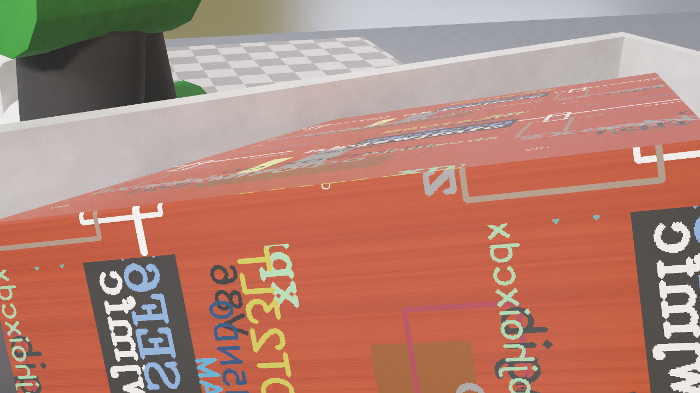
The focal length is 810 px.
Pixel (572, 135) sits 215 mm from the camera.
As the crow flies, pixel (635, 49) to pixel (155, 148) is 394 mm.
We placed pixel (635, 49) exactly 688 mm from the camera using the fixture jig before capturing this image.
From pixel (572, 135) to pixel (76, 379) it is 165 mm.
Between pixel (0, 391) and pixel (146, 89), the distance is 228 mm.
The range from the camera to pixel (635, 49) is 688 mm.
